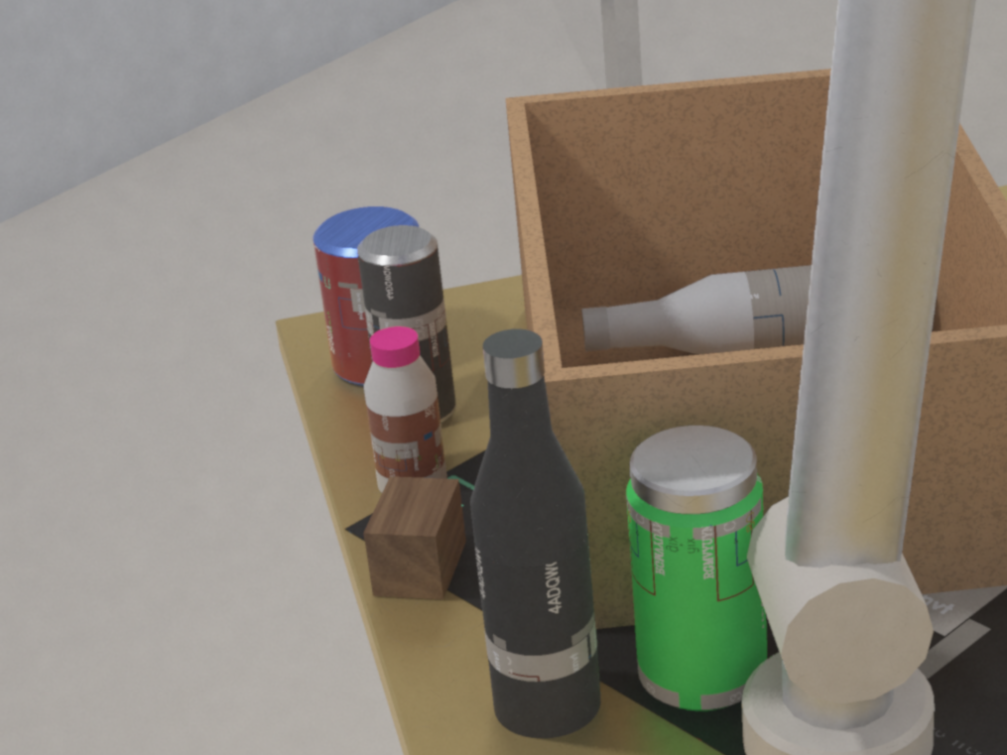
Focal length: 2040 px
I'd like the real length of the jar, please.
Approximately 16 centimetres.
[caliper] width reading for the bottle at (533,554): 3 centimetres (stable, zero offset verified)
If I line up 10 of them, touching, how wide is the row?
30 centimetres.
